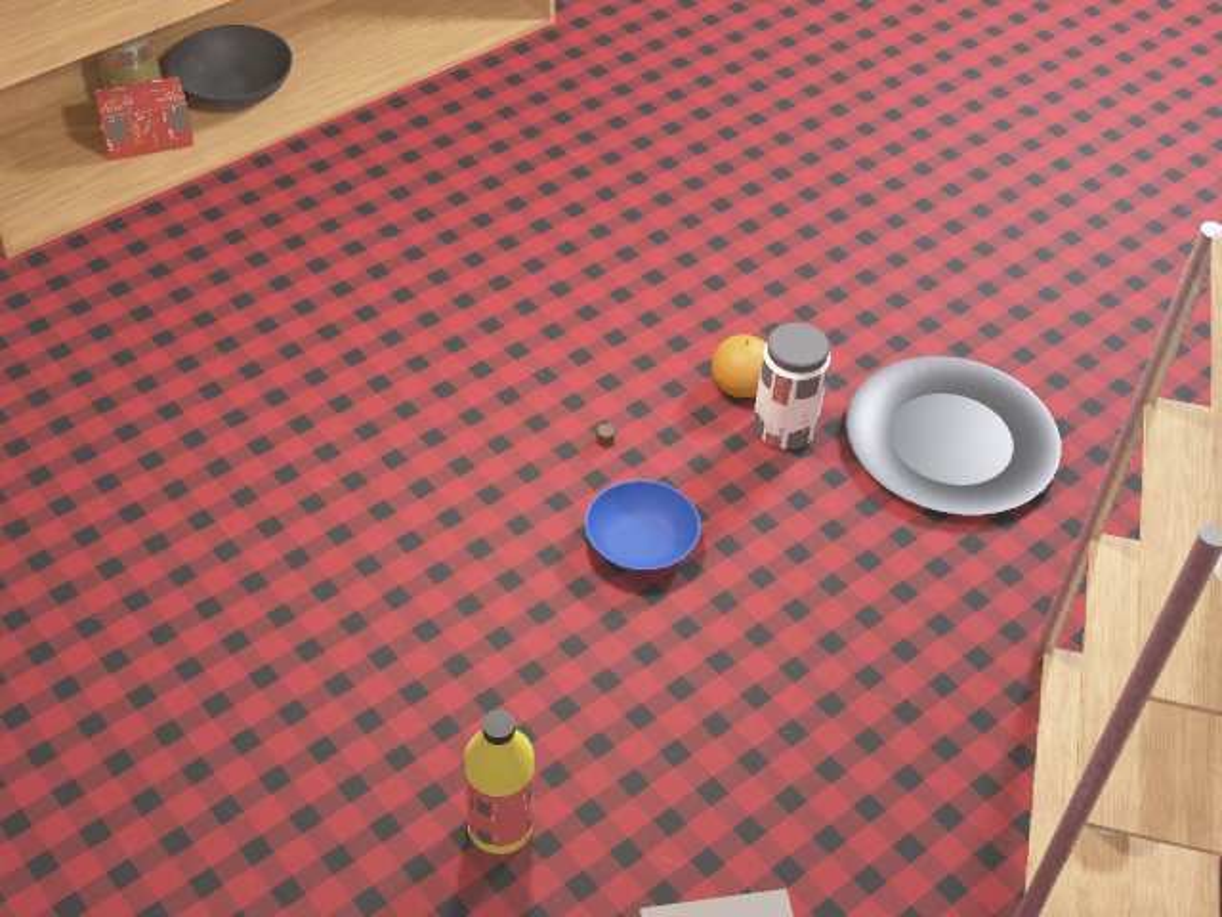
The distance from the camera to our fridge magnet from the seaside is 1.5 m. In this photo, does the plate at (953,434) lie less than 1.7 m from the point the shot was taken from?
No
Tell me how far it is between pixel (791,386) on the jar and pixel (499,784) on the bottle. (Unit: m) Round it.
Roughly 0.6 m in a straight line.
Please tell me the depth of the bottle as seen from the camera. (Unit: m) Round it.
1.6 m.
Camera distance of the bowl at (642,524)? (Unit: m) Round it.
Estimated at 1.9 m.
